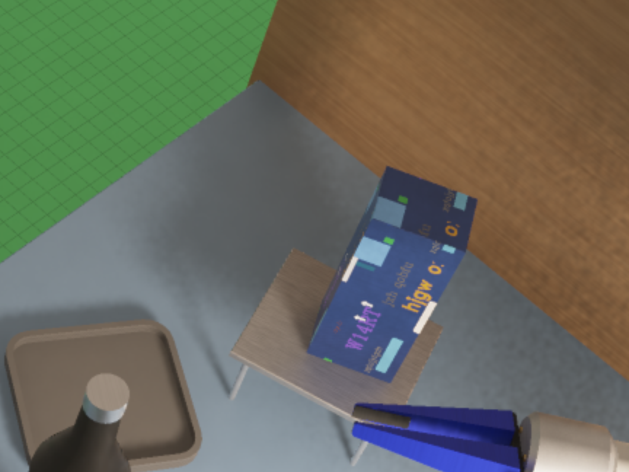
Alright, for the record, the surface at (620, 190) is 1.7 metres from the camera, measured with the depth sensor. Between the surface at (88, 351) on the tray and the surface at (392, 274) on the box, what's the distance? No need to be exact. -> 0.3 metres
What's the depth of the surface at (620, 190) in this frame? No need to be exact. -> 1.7 metres
